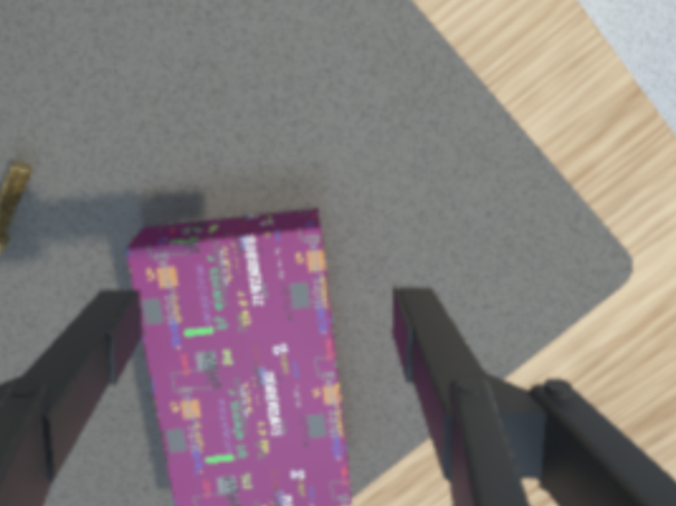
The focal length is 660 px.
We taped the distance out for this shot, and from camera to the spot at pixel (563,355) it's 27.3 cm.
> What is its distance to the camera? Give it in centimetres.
27.3
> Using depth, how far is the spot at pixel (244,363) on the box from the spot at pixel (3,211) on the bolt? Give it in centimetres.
10.2
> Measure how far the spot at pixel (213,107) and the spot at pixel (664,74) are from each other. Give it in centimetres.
88.8
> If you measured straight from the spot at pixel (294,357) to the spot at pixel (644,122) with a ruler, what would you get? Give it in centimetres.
15.2
